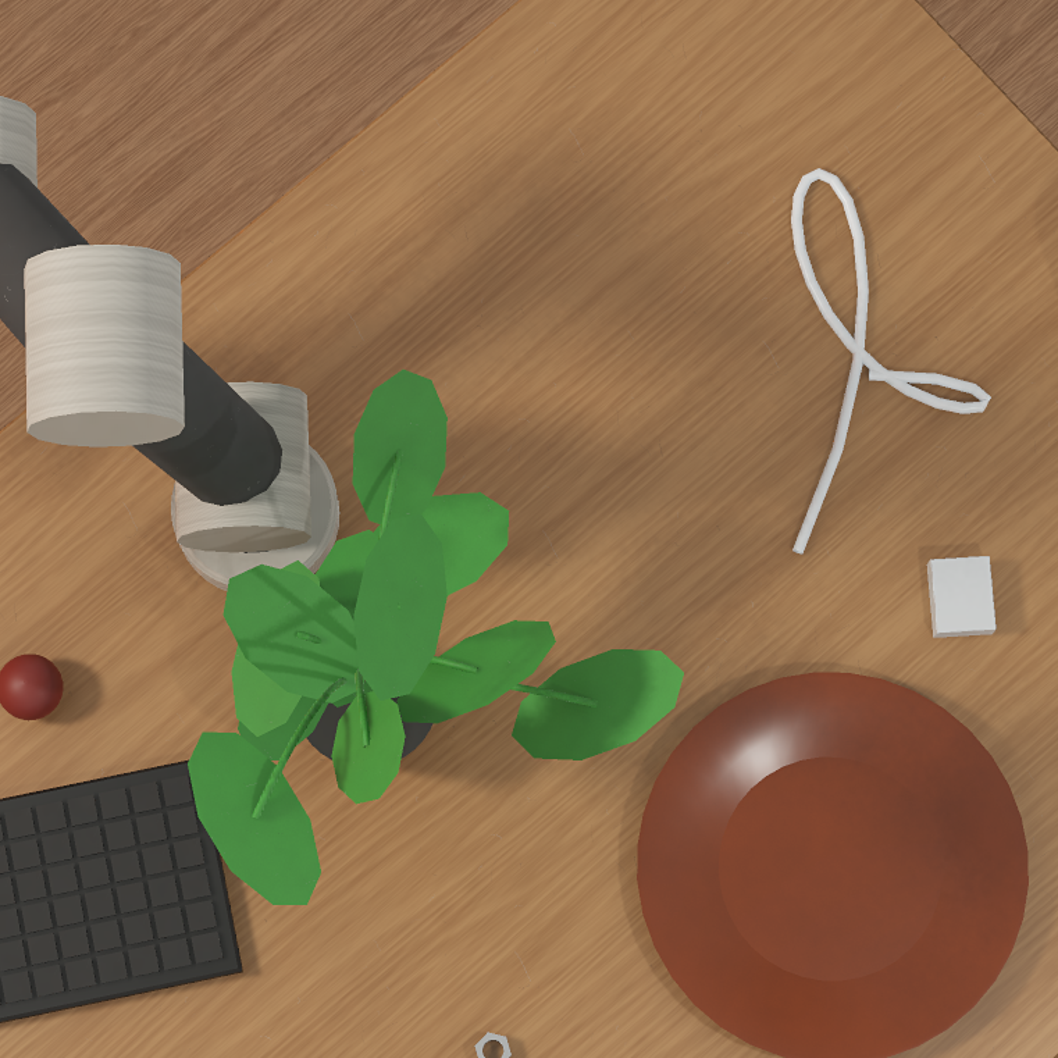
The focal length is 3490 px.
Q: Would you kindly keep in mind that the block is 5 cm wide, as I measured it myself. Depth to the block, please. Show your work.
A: Actual span ≈ 5.0 cm (given)
Endpoints: (931, 599), (992, 594)
Span in the image = √((992 - 931)² + (599 - 594)²) = 61 px
Distance = focal length · actual span / span in the image = 3490 · 5.0 / 61 = 286.1 cm
